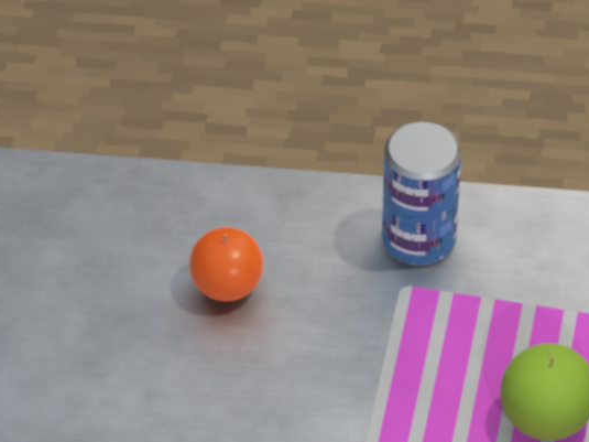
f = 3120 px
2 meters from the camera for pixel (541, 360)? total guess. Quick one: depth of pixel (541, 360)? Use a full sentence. The distance between the lens and pixel (541, 360) is 2.57 meters.
